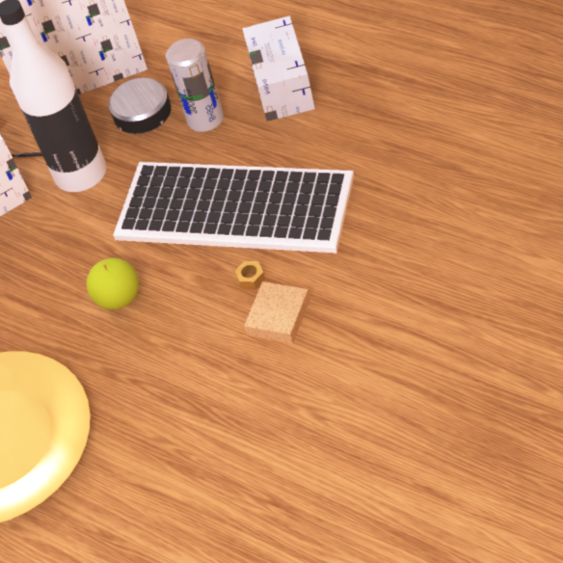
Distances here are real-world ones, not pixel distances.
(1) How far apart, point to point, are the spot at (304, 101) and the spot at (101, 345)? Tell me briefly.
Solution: approx 0.45 m
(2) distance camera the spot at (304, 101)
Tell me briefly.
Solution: 1.79 m or so.
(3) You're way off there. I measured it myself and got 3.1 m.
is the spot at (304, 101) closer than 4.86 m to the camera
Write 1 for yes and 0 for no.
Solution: 1
